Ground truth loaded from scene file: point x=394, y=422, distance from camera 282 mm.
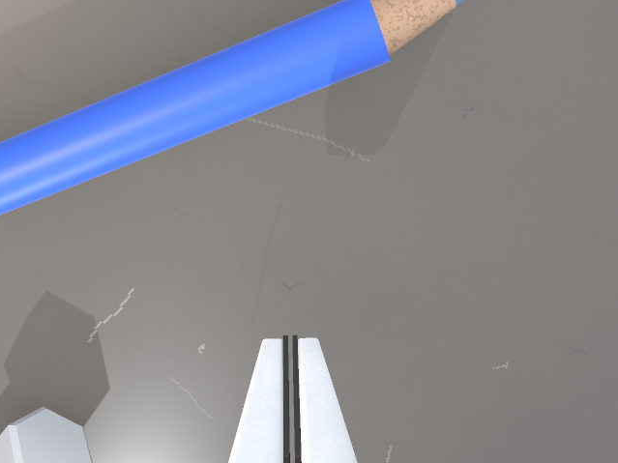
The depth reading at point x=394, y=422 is 282 mm.
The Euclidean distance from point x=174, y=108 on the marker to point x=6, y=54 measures 56 mm.
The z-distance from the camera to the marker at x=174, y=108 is 194 mm.
